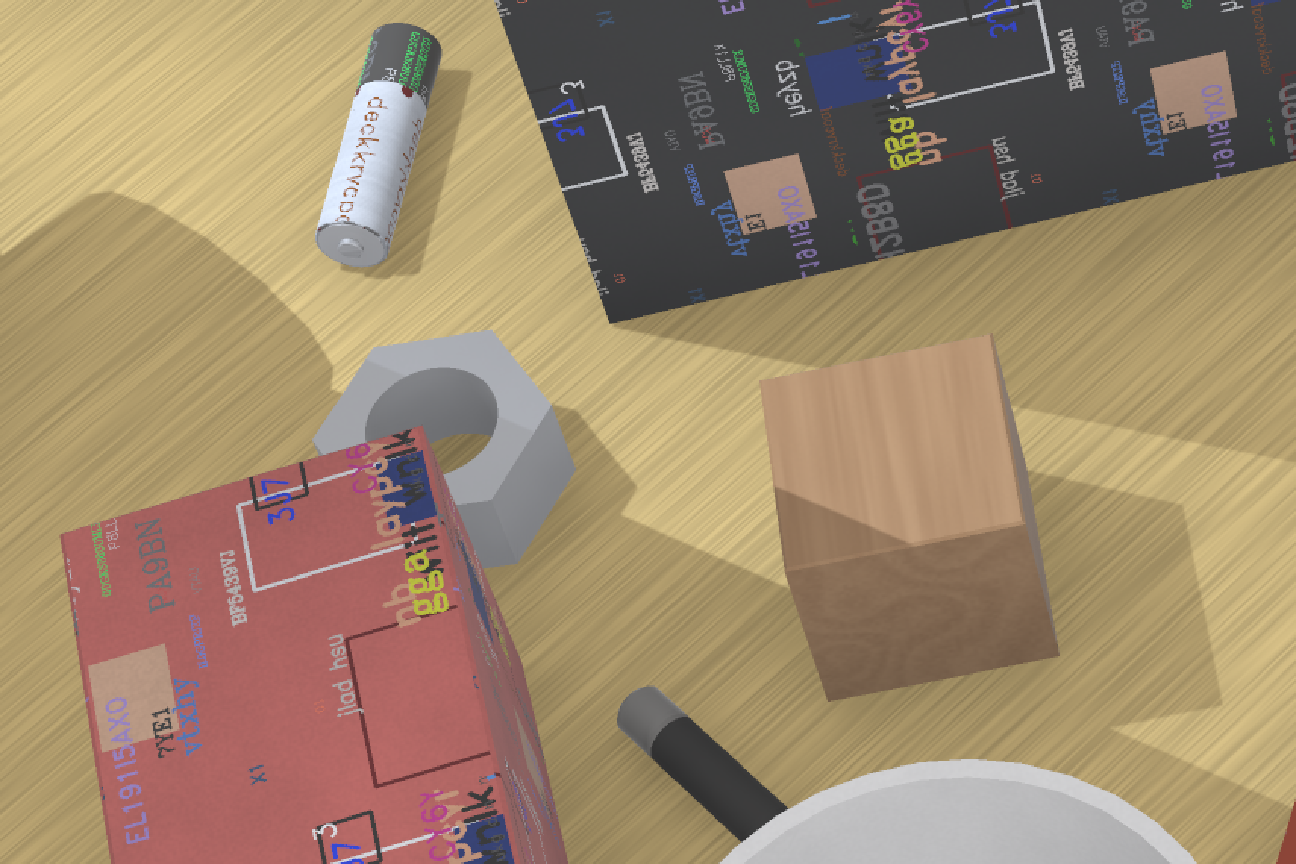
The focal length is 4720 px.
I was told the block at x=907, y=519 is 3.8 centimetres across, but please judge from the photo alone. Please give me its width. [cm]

approximately 4.3 centimetres

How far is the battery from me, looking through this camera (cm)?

approximately 90.2 centimetres

